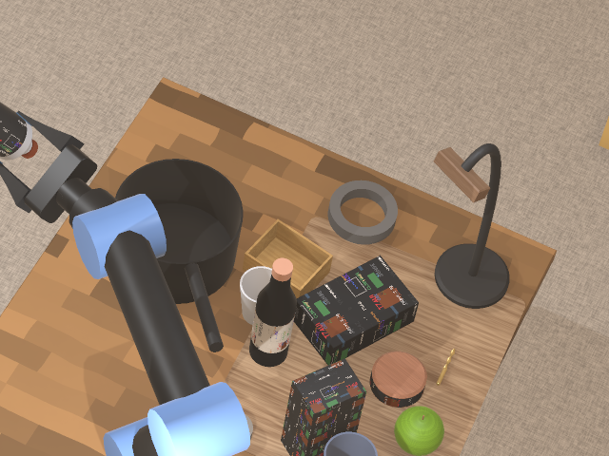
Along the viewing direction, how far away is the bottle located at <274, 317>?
The distance from the camera to the bottle located at <274, 317> is 11.1 ft.
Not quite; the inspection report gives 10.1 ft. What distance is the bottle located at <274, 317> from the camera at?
The z-distance from the camera to the bottle located at <274, 317> is 10.1 ft.
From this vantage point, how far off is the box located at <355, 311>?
The box located at <355, 311> is at a depth of 10.5 ft.
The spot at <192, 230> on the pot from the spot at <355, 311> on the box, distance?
In the real scene, the spot at <192, 230> on the pot and the spot at <355, 311> on the box are separated by 0.9 ft, point to point.
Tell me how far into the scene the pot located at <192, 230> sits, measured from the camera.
The distance between the lens and the pot located at <192, 230> is 10.8 ft.
